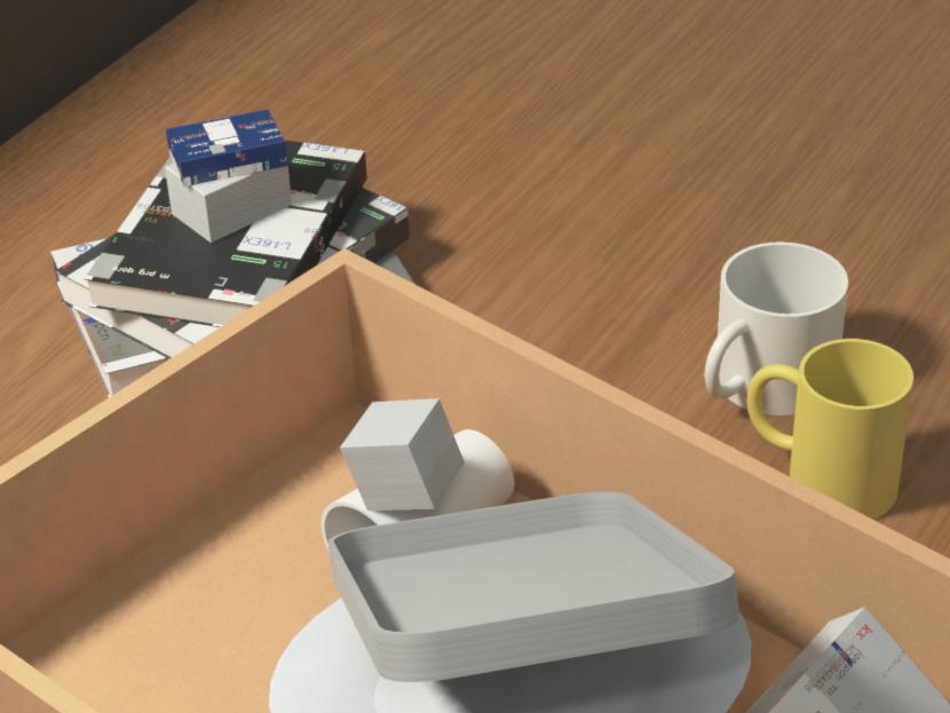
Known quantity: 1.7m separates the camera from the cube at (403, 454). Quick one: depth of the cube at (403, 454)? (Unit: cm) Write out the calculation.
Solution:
Distance from the camera = 170.0 cm (your figure)
Answer: 170.0 cm
